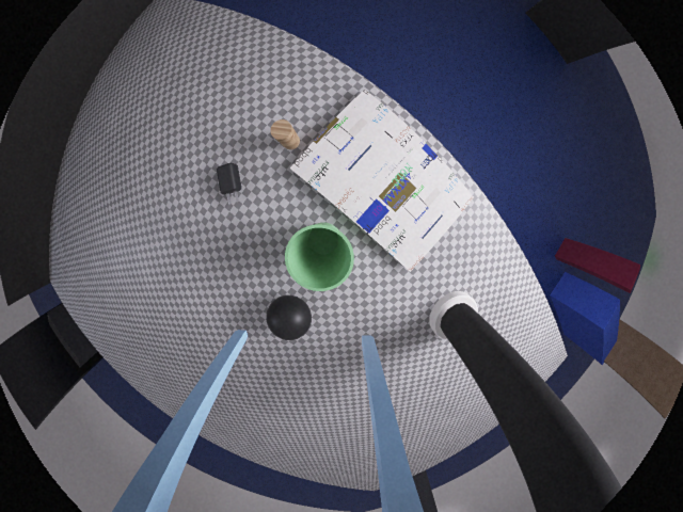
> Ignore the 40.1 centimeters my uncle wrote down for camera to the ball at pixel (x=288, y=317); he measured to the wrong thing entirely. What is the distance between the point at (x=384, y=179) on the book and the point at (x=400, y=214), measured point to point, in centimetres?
5.2
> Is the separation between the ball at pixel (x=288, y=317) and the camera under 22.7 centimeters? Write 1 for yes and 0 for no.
0
